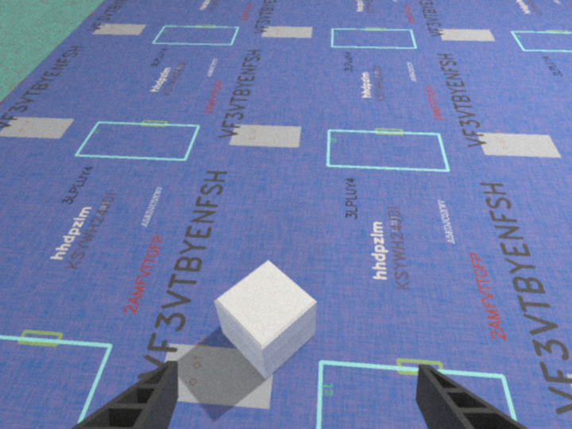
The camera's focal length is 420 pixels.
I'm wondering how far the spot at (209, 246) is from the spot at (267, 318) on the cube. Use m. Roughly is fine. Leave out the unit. 0.09
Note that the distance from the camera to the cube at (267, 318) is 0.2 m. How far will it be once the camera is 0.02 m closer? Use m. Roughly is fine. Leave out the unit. 0.18
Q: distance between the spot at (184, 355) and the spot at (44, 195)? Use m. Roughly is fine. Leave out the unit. 0.18
